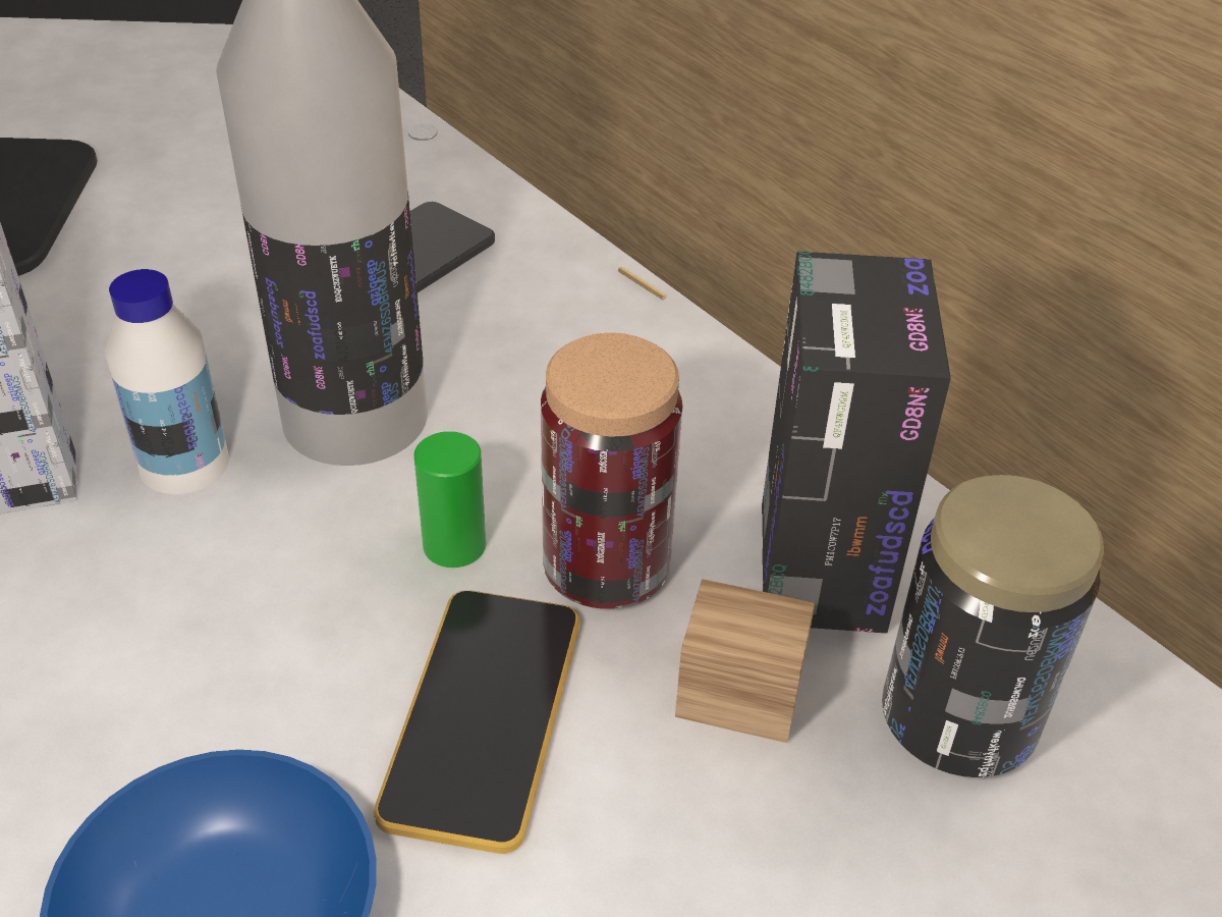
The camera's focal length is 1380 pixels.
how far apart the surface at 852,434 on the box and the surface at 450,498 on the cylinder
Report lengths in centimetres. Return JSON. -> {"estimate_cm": 21.4}
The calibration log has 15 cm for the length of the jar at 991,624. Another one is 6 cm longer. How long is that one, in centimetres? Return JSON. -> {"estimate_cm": 21}
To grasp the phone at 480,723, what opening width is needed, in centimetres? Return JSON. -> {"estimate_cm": 7.3}
